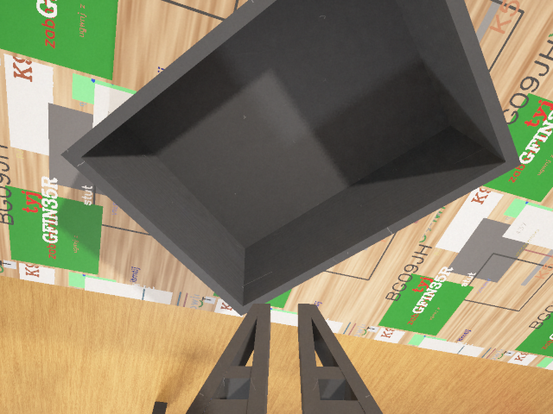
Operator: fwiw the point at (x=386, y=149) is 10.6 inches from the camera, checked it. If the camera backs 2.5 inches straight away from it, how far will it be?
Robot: 13.1 inches.
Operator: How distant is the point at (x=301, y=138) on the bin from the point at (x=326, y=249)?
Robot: 3.3 inches.
